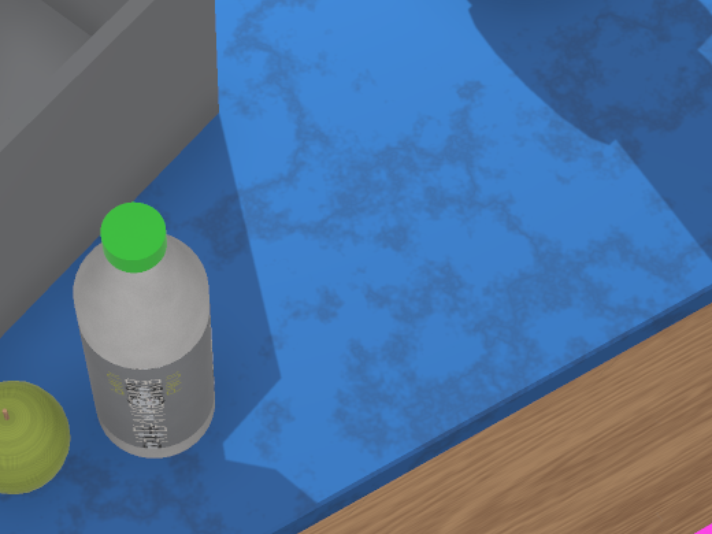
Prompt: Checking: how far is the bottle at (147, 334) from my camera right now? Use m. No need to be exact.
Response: 0.91 metres.

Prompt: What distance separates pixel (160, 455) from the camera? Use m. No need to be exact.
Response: 1.04 metres.

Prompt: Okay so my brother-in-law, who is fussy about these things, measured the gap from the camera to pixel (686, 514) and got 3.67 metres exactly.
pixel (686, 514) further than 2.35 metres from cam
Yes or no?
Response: Yes.

